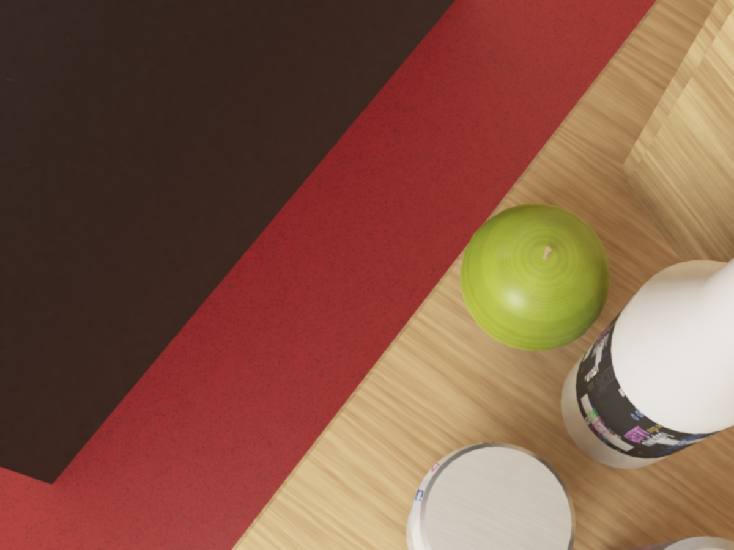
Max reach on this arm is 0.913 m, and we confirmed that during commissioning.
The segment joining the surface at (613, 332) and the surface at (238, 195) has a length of 0.937 m.
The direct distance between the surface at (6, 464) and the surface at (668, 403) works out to 0.983 m.
